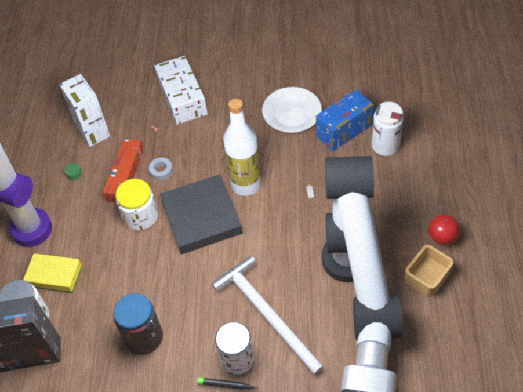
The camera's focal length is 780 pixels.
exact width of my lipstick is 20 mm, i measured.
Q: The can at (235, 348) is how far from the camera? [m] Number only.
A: 1.58
